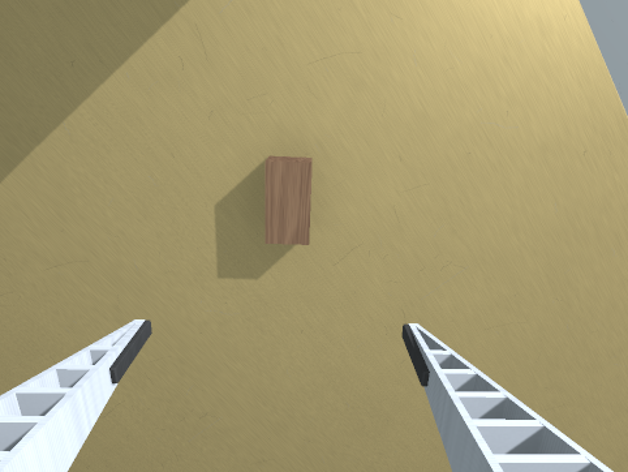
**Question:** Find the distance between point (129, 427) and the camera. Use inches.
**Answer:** 16

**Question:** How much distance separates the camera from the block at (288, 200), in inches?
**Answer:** 12

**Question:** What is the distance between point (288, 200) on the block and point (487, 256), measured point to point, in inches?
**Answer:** 8

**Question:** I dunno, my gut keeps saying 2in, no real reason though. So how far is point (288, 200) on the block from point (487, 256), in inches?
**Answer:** 8

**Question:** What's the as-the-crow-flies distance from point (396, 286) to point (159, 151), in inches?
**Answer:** 10

